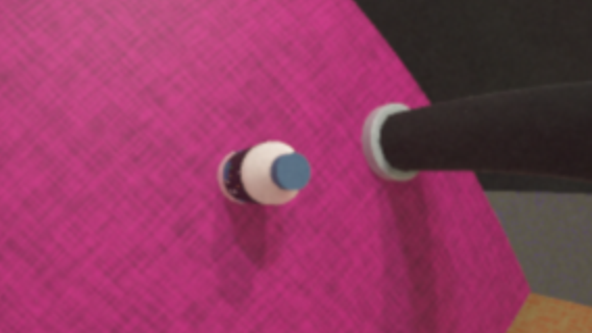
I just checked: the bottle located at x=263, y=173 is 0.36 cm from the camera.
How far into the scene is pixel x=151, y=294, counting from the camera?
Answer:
0.4 m
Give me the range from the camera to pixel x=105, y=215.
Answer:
0.39 m
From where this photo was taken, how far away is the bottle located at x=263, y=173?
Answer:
About 0.36 m, going by the photo. Is 0.36 cm a typo?
